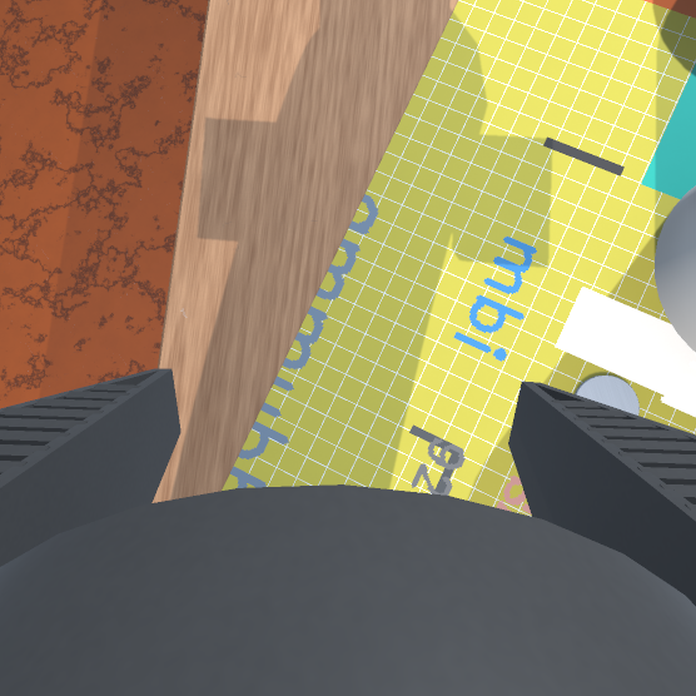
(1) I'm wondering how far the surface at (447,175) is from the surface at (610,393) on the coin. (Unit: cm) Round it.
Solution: 11cm
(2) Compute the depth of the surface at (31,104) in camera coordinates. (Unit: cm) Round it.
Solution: 124cm
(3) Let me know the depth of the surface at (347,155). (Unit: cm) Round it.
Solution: 21cm
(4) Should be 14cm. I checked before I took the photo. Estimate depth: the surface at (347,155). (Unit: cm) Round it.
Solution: 14cm
